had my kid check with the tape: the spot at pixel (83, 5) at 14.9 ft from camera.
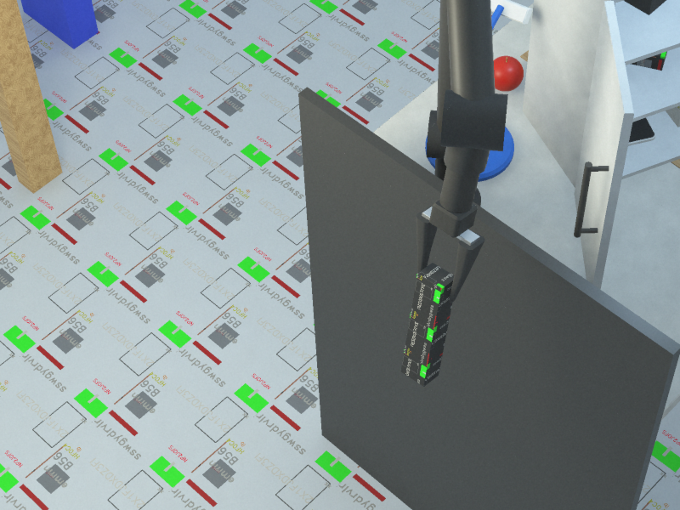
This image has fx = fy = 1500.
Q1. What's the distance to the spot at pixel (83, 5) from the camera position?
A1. 14.9 ft.

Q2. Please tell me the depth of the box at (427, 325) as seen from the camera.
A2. 8.4 ft.

